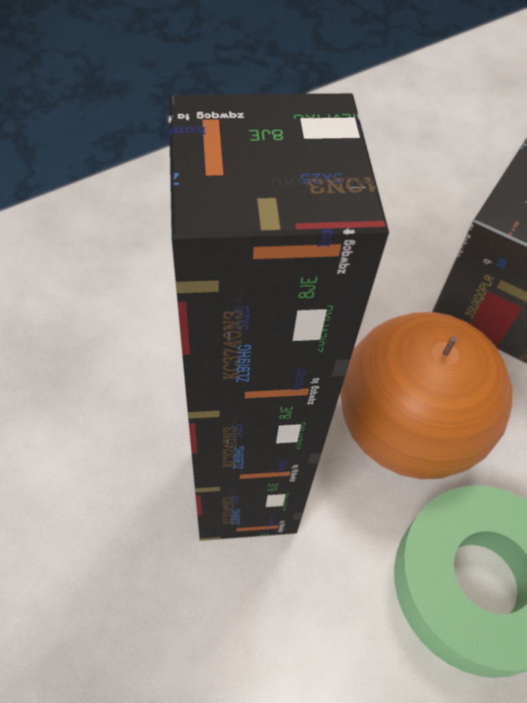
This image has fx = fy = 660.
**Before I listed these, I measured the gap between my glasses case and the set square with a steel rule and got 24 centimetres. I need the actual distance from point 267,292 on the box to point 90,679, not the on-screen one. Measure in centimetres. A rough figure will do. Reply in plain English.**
Point 267,292 on the box and point 90,679 are 19 centimetres apart.

